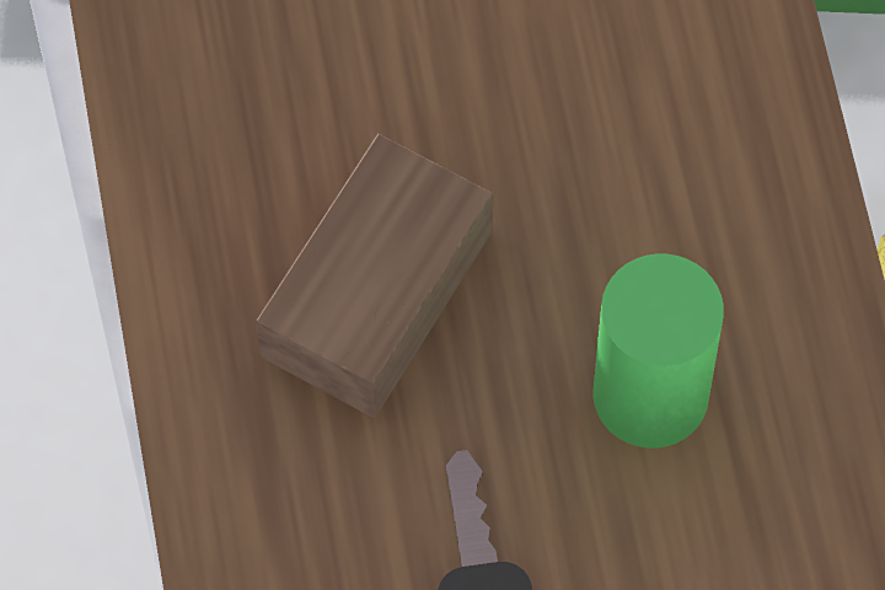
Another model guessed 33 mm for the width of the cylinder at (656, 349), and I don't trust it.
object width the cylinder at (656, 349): 26 mm
